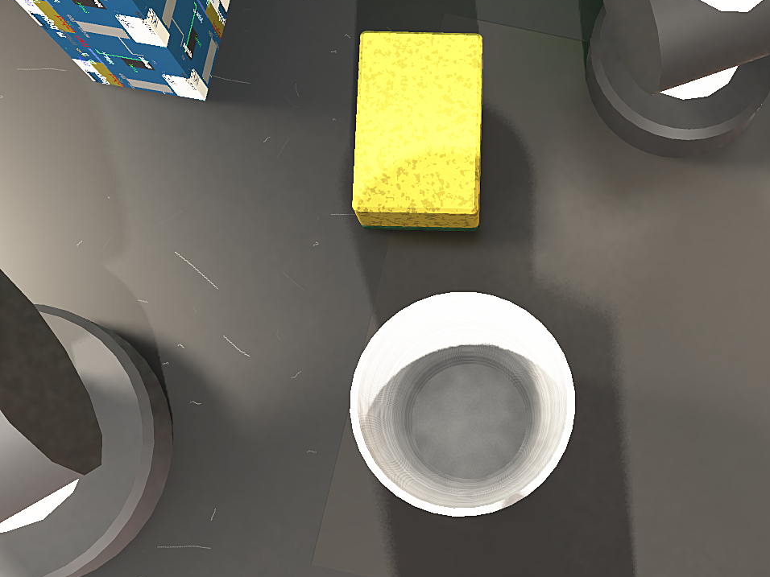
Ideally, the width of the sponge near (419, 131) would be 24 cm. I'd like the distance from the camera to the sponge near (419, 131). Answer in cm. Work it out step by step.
Real size: about 6.2 cm
Edge pixels: (356, 129), (480, 132)
Size in the image = sqrt((480 - 356)^2 + (132 - 129)^2) = 124 px
Focal length: about 1000 px
Distance = focal length * real size / size in the image = 1000 * 6.2 / 124 = 50.0 cm
